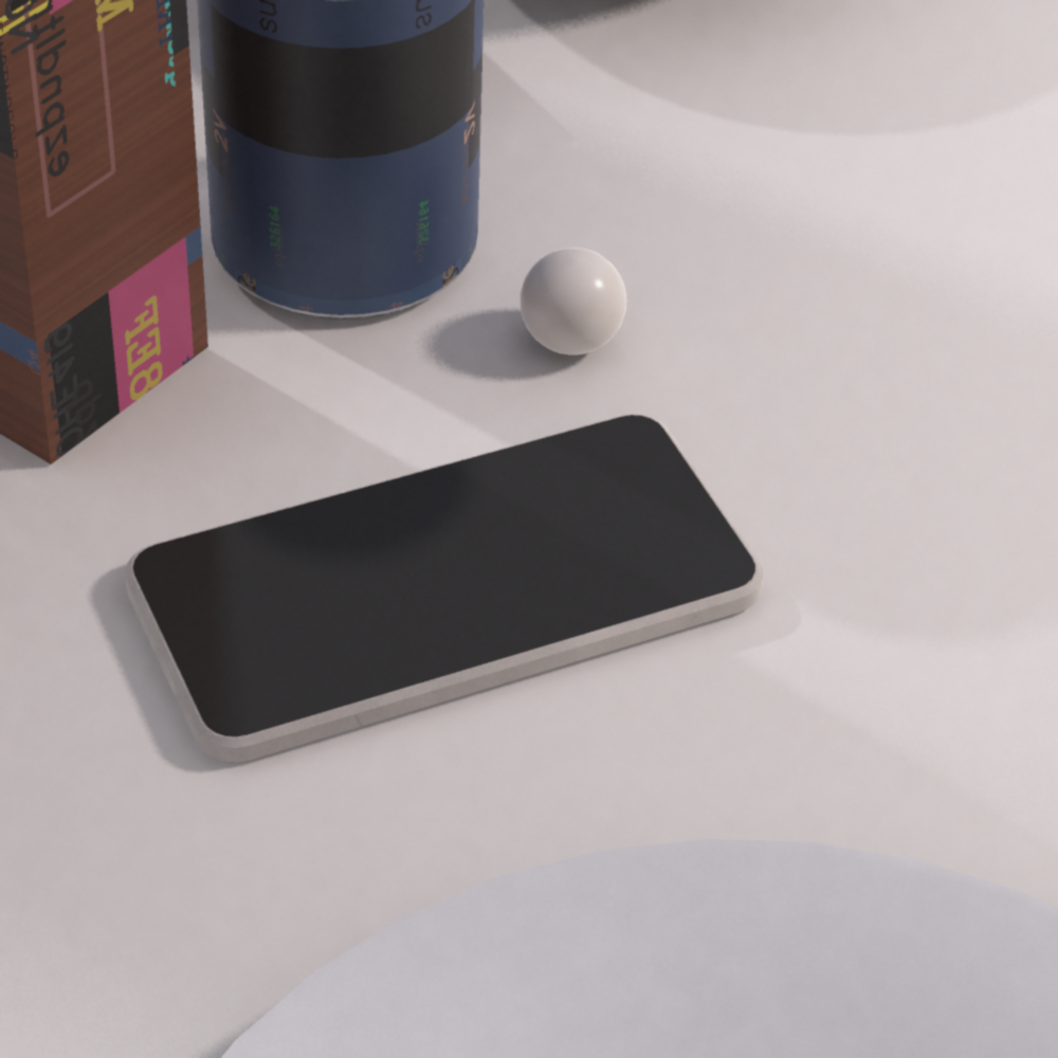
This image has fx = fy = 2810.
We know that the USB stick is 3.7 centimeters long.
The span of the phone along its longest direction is 14.6 centimeters.
